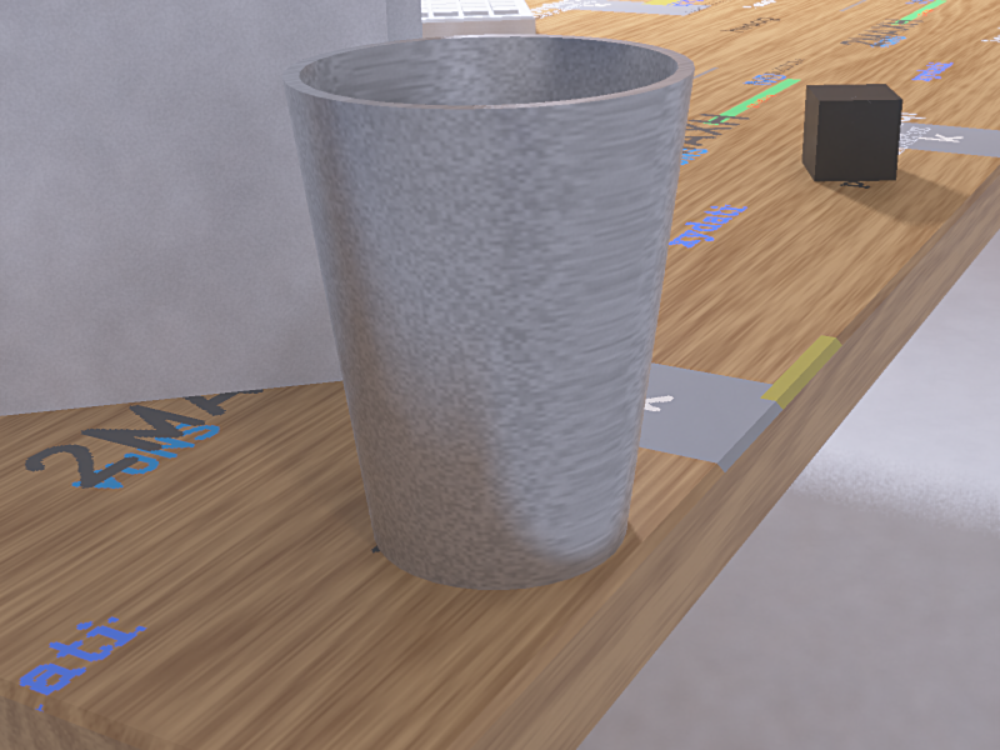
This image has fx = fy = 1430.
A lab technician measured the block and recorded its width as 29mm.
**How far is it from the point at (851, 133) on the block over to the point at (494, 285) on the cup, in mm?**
It comes to 269mm.

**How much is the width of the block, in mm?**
29mm wide.

